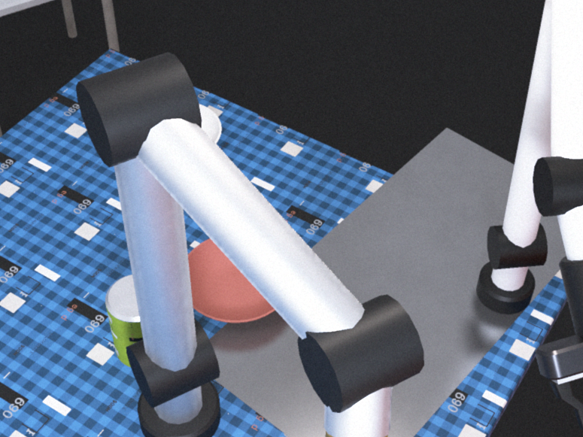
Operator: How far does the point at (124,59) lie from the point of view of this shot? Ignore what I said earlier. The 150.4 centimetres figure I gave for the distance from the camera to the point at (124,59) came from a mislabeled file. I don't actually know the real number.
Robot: 168.9 centimetres.
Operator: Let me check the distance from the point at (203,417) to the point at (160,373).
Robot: 12.3 centimetres.
